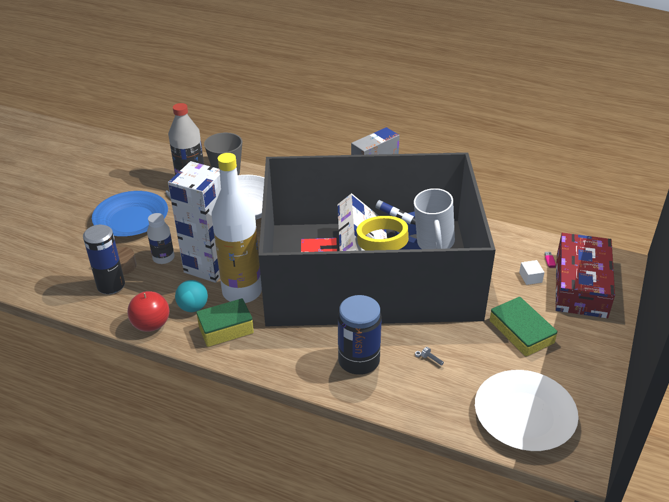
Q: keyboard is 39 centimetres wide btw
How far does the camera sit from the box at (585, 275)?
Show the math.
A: True size ≈ 10.3 cm
Opposite edges: (556, 274), (613, 276)
Apparent size = √((613 − 556)² + (276 − 274)²) = 57 px
Focal length ≈ 790 px
Distance = focal length × true size ÷ apparent size = 790 × 10.3 ÷ 57 = 142.8 cm
